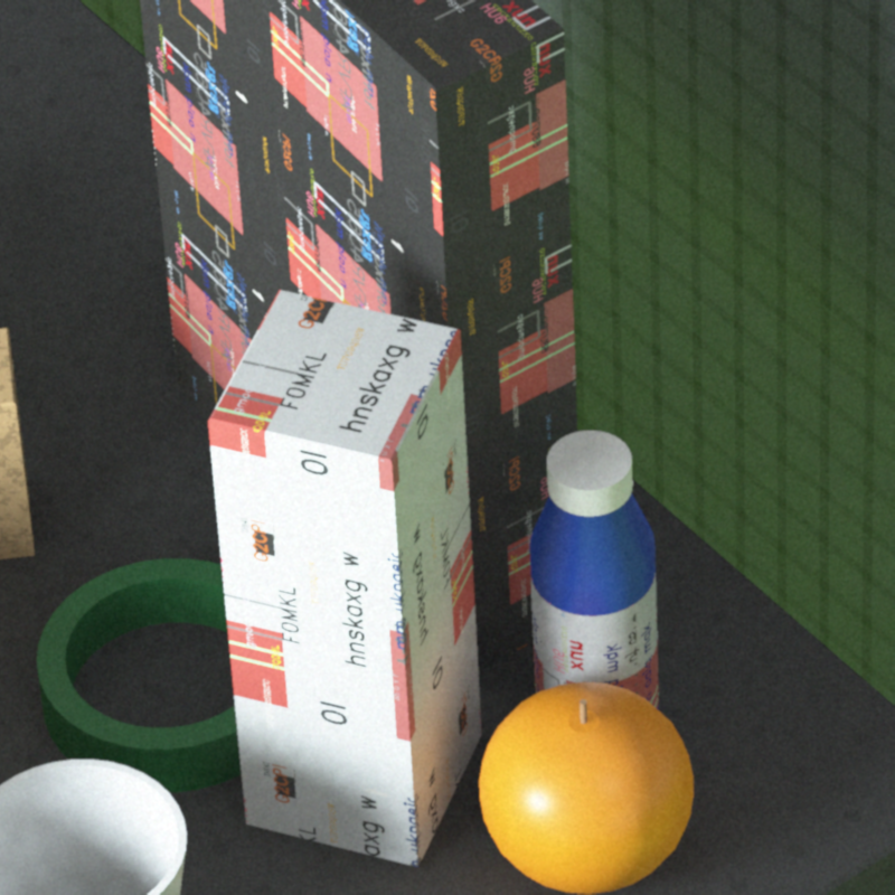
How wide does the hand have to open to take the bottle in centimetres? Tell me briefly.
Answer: Approximately 4 cm.
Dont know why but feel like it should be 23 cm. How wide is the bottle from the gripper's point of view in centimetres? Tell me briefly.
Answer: roughly 4 cm
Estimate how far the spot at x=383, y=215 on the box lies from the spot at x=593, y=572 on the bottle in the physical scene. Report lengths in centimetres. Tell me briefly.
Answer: Close to 15 cm.
